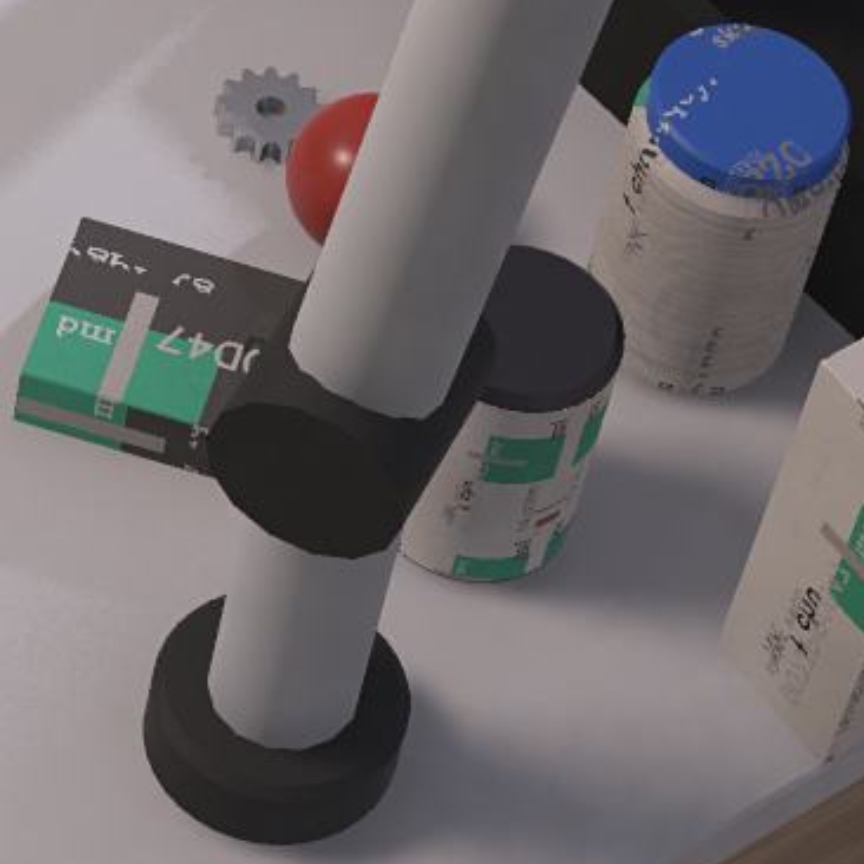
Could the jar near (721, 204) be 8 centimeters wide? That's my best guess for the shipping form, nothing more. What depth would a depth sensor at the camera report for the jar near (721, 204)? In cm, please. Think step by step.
Real size ≈ 7.8 cm
Edges: (615, 175), (819, 243)
Apparent size = √((819 − 615)² + (243 − 175)²) = 215 px
Focal length ≈ 4690 px
Distance = focal length × real size ÷ apparent size = 4690 × 7.8 ÷ 215 = 170.1 cm
